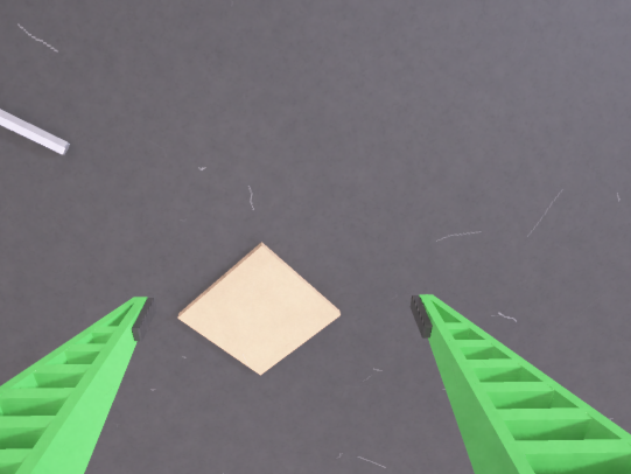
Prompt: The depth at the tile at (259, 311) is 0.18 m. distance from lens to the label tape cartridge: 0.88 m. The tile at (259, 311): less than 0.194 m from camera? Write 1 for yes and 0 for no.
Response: 1

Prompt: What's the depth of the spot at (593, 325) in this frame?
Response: 0.213 m

